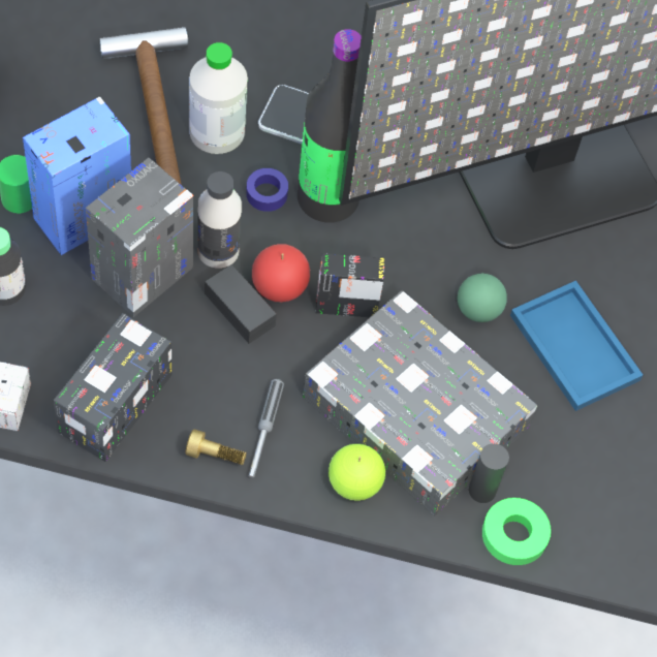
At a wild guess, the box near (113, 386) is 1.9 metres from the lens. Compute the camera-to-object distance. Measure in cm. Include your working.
Actual size ≈ 15.1 cm
Endpoints: (72, 440), (154, 333)
Apparent size = √((154 − 72)² + (440 − 333)²) = 135 px
Focal length ≈ 1760 px
Distance from the camera = focal length × actual size / apparent size = 1760 × 15.1 / 135 = 196.9 cm
